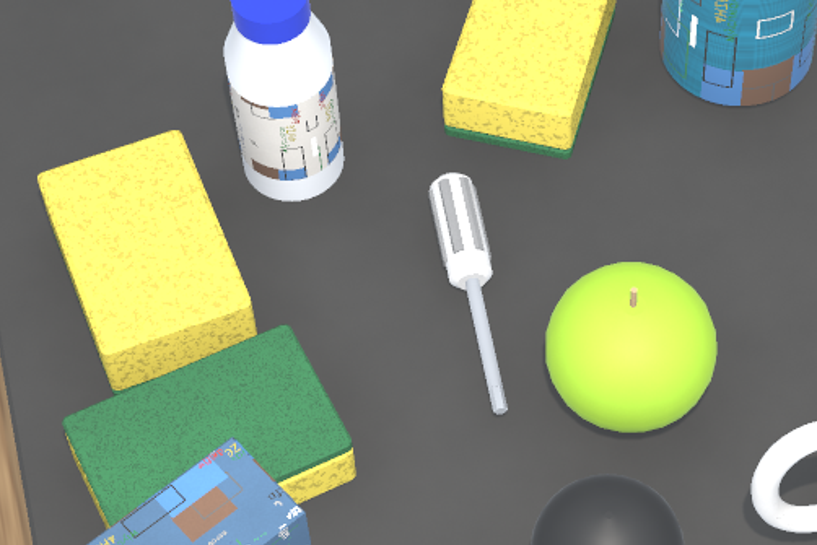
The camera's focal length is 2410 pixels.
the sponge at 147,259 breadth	61 millimeters.
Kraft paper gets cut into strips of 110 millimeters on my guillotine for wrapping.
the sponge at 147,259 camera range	945 millimeters.
